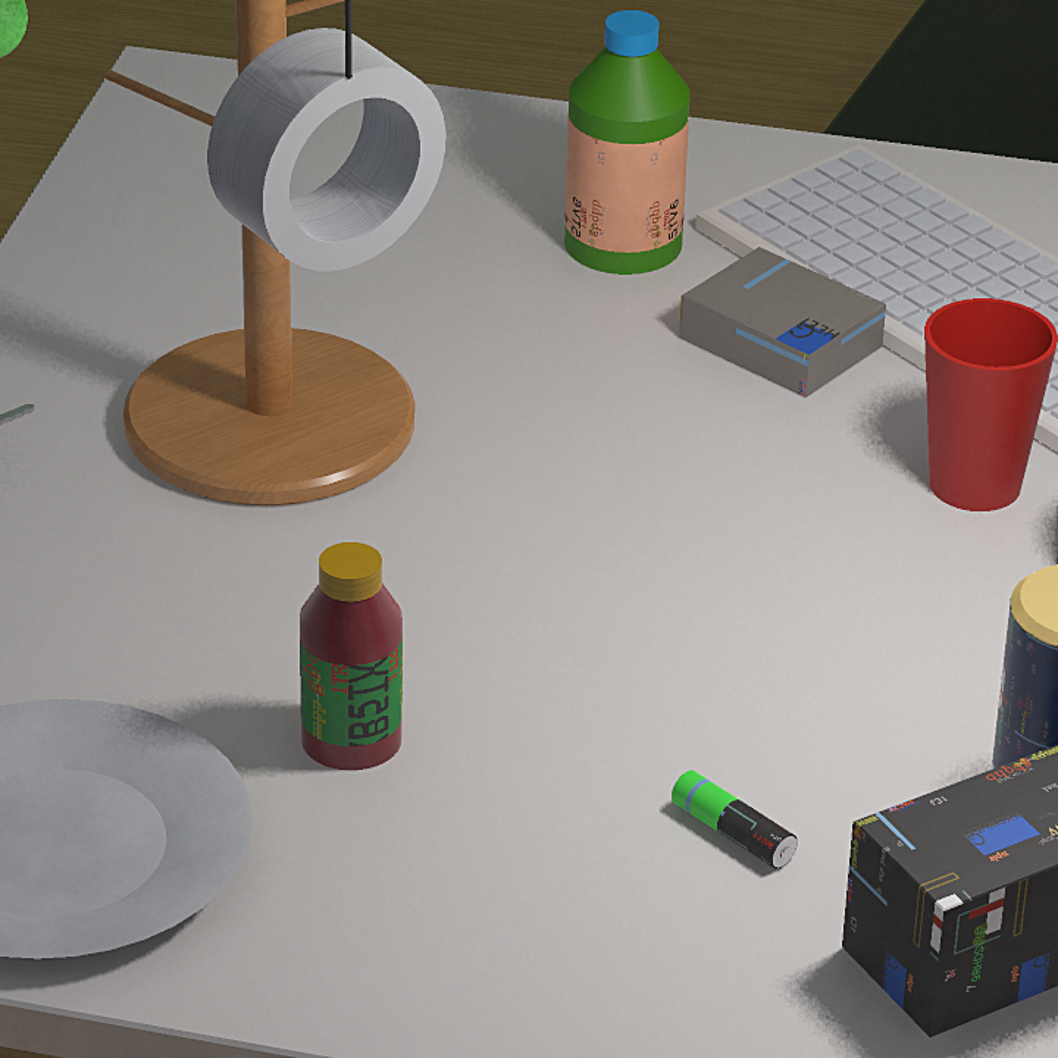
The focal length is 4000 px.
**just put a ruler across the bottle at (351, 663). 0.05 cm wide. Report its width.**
It looks closer to 0.05 meters, so I'd double-check that 0.05 cm.

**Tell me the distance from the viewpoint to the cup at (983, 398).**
2.05 meters.

